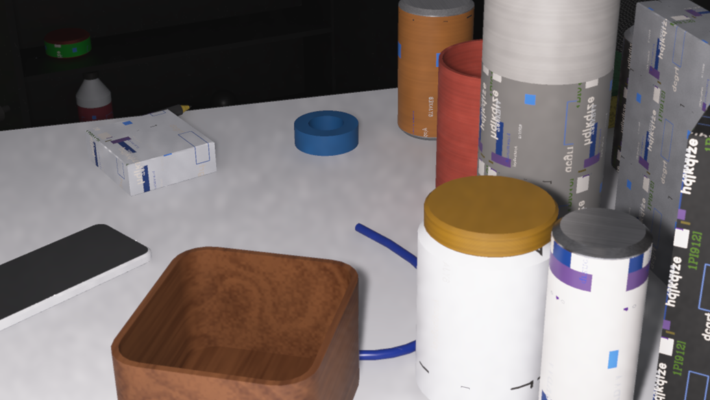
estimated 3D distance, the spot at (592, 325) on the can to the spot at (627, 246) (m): 0.048
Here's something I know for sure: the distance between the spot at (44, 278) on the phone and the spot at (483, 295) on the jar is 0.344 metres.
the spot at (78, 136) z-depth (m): 1.067
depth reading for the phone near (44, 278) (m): 0.828
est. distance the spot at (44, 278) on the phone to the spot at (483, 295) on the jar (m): 0.344
